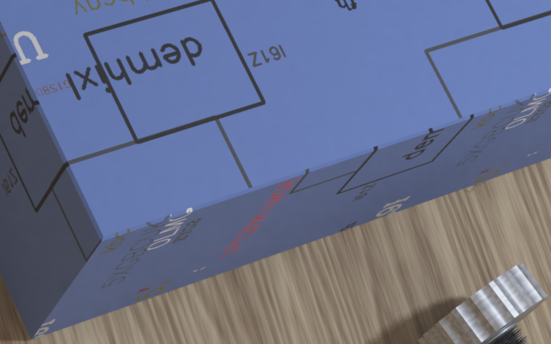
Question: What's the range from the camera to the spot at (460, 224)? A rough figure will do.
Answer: Roughly 75 centimetres.

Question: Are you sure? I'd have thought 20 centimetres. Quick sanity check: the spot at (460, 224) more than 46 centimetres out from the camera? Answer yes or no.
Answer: Yes.

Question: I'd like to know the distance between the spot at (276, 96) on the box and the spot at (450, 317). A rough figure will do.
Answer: Roughly 9 centimetres.

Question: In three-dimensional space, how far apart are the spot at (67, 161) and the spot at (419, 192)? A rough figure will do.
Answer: Roughly 14 centimetres.

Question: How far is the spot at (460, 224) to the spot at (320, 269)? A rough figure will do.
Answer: Roughly 5 centimetres.

